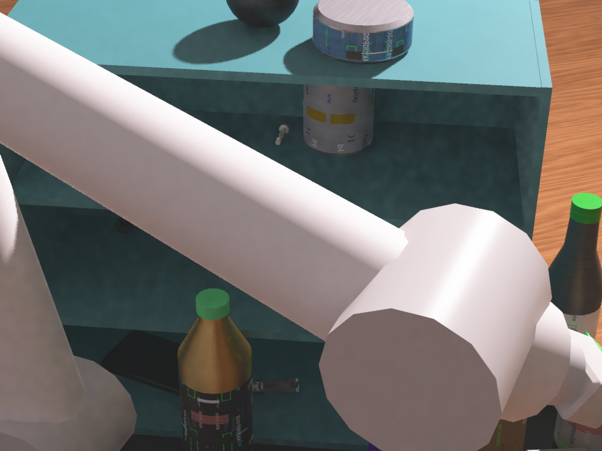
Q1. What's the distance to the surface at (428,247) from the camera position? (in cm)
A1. 68.4cm

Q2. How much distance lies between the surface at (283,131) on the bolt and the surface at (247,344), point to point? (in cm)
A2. 21.2cm

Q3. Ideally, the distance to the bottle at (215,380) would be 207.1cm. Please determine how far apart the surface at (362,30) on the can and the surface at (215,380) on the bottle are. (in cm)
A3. 33.9cm

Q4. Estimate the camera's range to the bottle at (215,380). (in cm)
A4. 110.4cm

